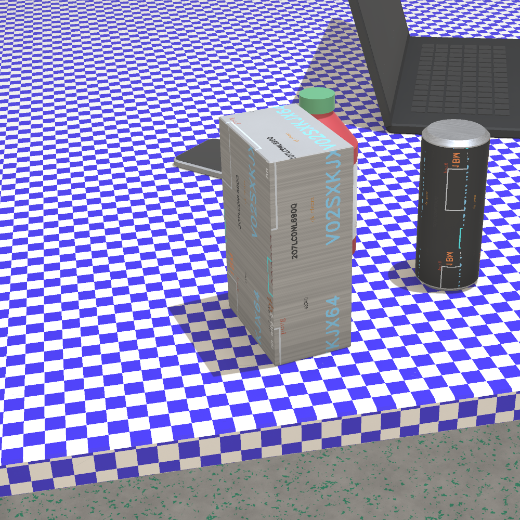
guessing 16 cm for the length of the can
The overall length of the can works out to 14 cm.
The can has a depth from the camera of 80 cm.
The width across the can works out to 5 cm.
